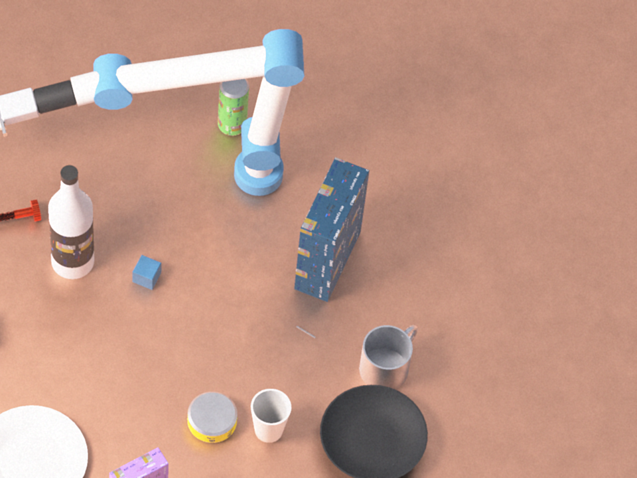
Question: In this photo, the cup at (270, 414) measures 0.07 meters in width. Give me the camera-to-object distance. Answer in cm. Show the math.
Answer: True span ≈ 7.0 cm (your figure)
Endpoints: (252, 409), (286, 421)
Span in the image = sqrt((286 - 252)^2 + (421 - 409)^2) = 36 px
Focal length ≈ 2730 px
Depth = focal length * true span / span in the image = 2730 * 7.0 / 36 = 530.8 cm
